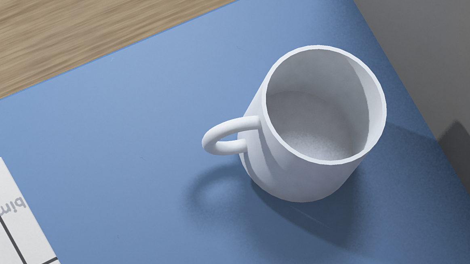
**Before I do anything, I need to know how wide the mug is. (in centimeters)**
The span of the mug from edge to edge is 11.9 centimetres.

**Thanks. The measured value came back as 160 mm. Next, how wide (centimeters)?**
Width-wise, the mug comes in at 16 centimetres.

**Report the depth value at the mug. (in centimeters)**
Seen from the camera, the mug lies at a depth of 157.5 centimetres.

